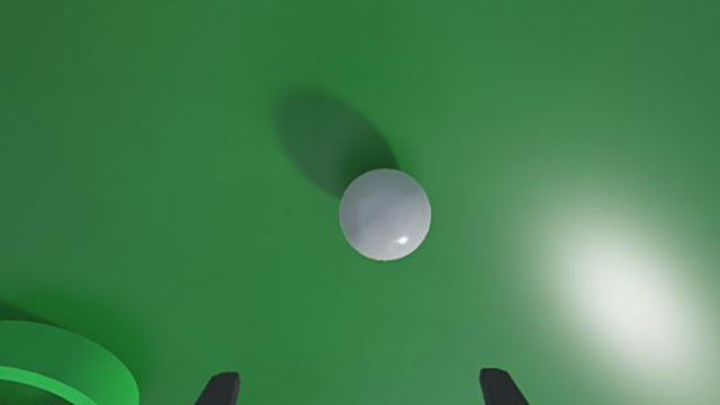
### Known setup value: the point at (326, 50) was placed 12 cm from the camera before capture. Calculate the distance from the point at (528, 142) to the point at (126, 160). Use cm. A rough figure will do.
12 cm.

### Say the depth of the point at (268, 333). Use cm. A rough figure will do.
17 cm.

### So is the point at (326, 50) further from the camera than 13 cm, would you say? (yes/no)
No.

